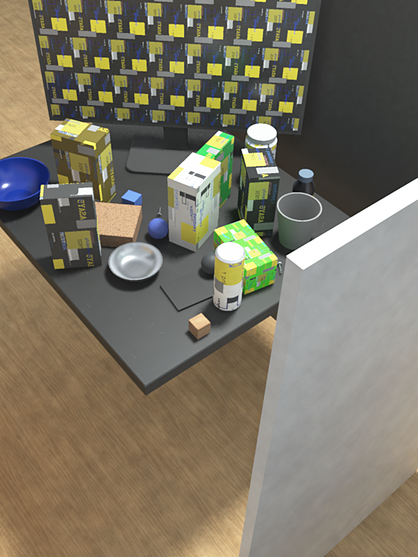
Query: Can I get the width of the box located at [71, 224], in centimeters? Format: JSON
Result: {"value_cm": 9.5}
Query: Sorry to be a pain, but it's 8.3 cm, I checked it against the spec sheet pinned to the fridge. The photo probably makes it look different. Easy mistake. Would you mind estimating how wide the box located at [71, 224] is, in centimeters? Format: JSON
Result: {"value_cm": 8.3}
